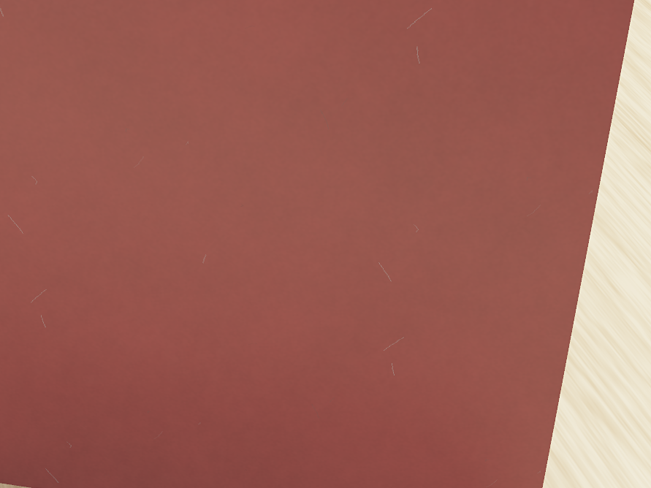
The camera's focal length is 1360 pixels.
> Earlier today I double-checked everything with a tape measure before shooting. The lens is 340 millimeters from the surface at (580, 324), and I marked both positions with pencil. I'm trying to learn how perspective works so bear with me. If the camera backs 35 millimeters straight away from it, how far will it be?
It works out to 375 millimeters.
